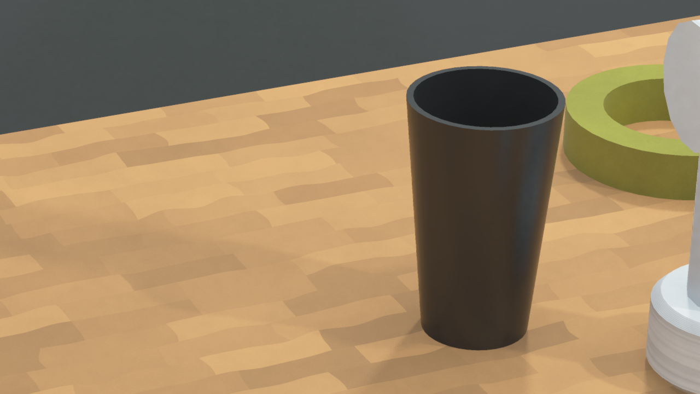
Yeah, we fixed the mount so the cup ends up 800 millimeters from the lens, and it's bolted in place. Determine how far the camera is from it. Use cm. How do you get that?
Distance ≈ 80.0 cm (from the question)
So the depth is 80.0 cm.
